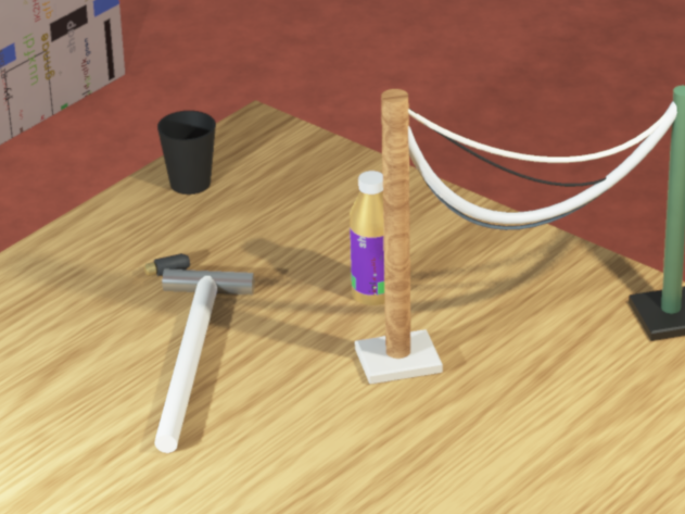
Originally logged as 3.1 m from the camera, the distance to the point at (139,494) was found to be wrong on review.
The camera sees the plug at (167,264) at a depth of 3.18 m.
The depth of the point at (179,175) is 3.33 m.
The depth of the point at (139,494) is 2.84 m.
